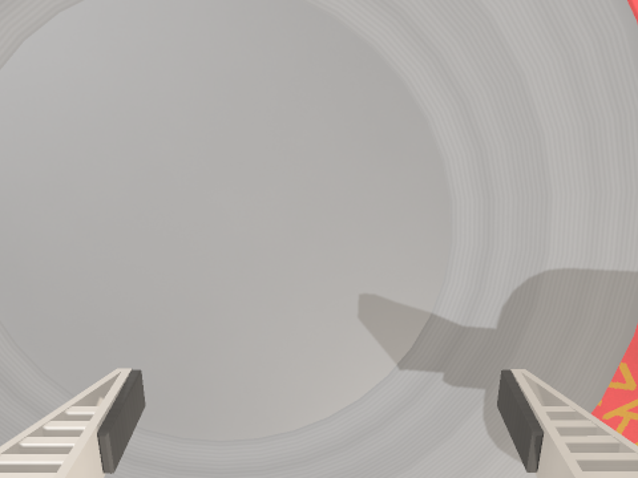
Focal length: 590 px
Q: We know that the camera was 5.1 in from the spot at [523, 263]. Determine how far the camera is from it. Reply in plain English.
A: That's 5.1 in.
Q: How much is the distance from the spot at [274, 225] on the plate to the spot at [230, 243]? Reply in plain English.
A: Straight line: 0.4 in.
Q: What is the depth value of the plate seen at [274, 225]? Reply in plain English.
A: The camera is 5.2 in from the plate seen at [274, 225].
